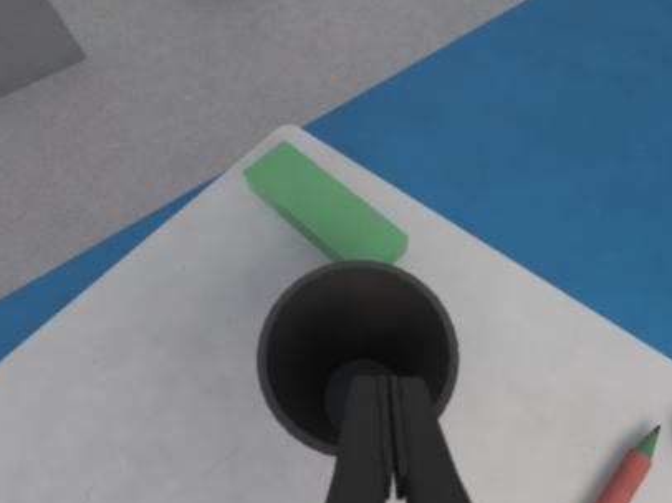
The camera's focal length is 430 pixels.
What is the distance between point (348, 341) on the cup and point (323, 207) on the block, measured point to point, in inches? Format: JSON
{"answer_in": 3.5}
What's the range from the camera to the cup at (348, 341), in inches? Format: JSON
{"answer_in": 8.2}
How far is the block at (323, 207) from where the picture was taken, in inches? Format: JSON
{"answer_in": 10.3}
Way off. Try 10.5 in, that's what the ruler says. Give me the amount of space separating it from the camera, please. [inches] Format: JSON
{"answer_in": 10.5}
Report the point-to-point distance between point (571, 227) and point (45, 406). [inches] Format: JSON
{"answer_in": 12.9}
